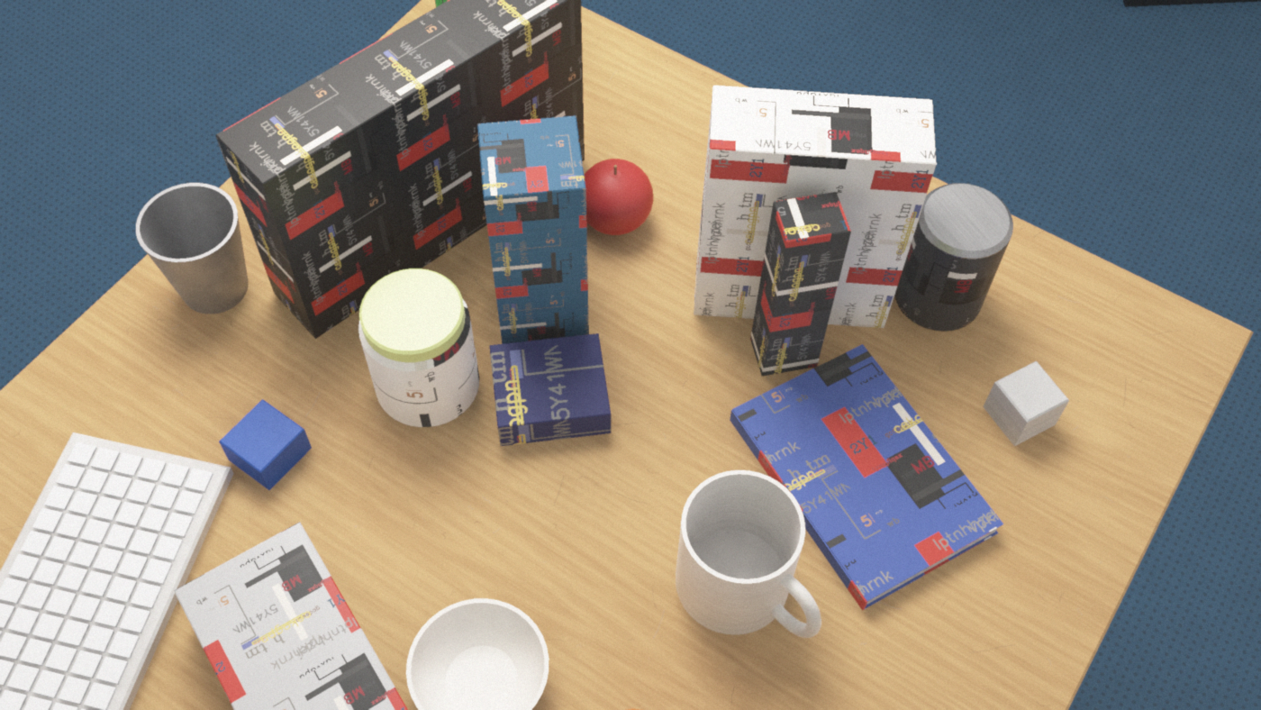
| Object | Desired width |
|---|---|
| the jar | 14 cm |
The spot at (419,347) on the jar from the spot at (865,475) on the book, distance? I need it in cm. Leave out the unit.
35
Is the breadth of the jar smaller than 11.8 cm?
yes
